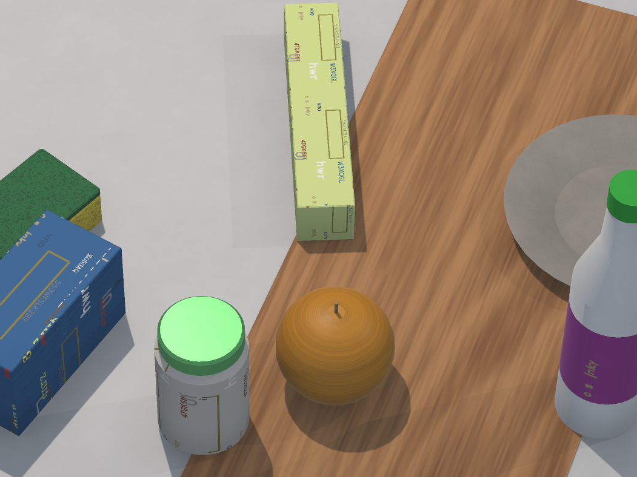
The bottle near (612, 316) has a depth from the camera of 1.76 m.
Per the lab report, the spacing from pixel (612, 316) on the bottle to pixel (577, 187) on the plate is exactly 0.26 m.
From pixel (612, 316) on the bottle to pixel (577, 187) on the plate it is 0.26 m.
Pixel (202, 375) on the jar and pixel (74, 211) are 0.22 m apart.
